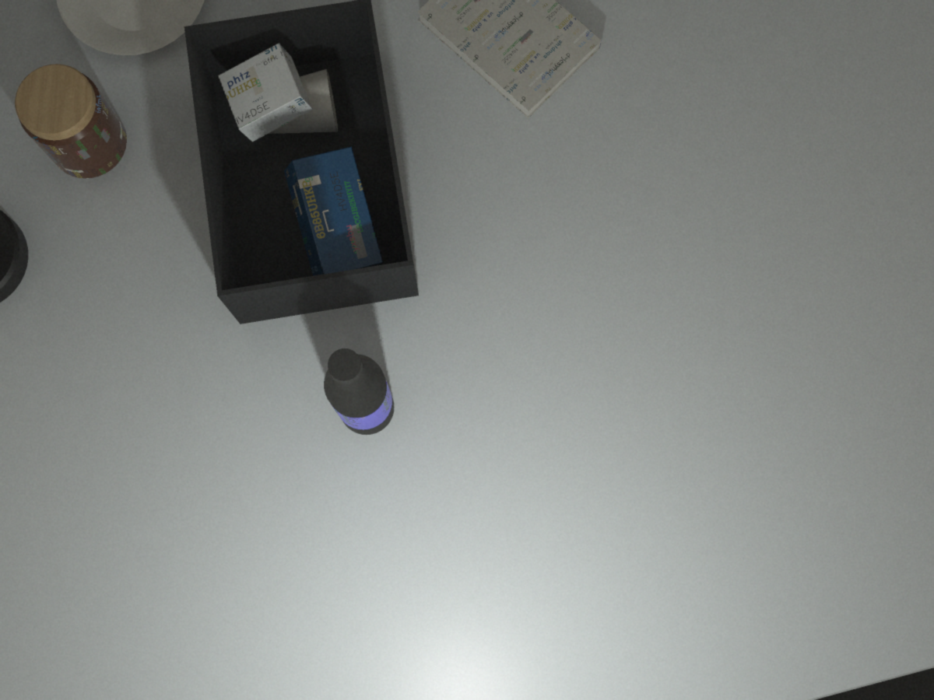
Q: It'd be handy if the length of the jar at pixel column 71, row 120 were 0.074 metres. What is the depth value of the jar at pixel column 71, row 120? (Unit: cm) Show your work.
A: Real size ~ 13.5 cm
Edge pixels: (28, 74), (114, 165)
Size in pixels = sqrt((114 - 28)**2 + (165 - 74)**2) = 125 px
Focal length ~ 1180 px
Depth = focal length * real size / size in pixels = 1180 * 13.5 / 125 = 127.4 cm
